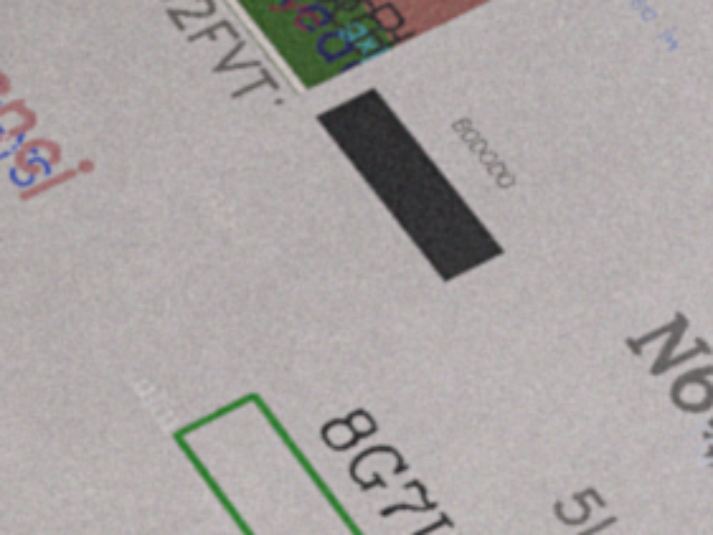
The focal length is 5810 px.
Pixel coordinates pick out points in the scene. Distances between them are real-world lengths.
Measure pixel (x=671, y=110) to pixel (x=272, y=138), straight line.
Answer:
3.5 cm
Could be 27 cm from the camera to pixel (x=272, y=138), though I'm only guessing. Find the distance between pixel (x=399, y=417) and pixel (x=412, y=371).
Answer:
0.5 cm
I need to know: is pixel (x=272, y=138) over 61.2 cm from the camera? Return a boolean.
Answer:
false
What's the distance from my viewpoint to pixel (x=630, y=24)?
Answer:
50.8 cm
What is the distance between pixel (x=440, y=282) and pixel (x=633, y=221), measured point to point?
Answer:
1.8 cm
